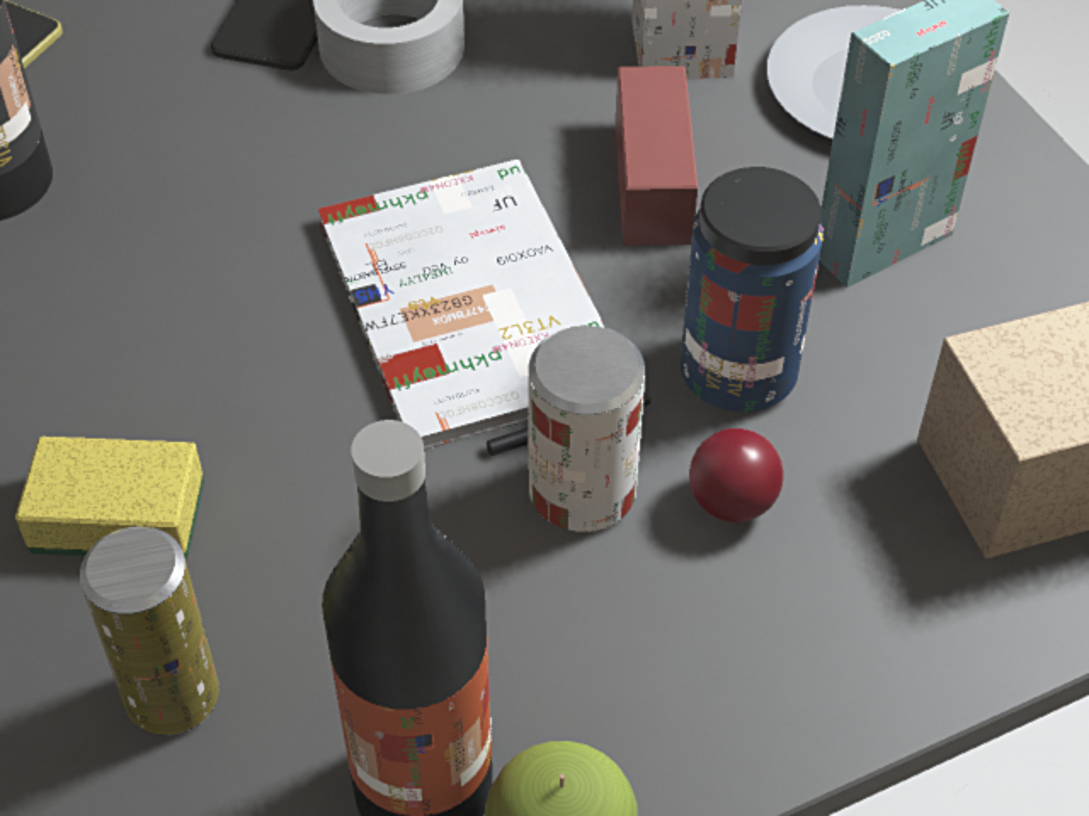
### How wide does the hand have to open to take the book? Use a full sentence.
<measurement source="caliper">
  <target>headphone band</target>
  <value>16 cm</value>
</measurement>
Measured across, the book comes to 14.9 cm.

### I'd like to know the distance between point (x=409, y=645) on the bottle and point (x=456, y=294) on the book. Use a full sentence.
Taking depth into account, point (x=409, y=645) on the bottle and point (x=456, y=294) on the book are 42.5 cm apart.

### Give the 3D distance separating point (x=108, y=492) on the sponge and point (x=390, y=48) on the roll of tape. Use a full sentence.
The vector from point (x=108, y=492) on the sponge to point (x=390, y=48) on the roll of tape has a length of 42.3 cm.

